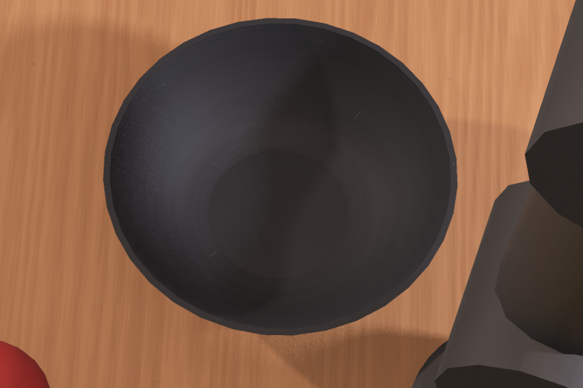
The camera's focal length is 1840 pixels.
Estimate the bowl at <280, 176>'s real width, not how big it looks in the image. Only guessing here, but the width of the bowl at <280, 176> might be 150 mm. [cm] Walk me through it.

Distance: about 83.8 cm
Endpoints: (103, 177), (456, 177)
Apparent size = 456 - 103 = 353 px
True size = distance * apparent size / focal length = 83.8 * 353 / 1840 = 16.1 cm
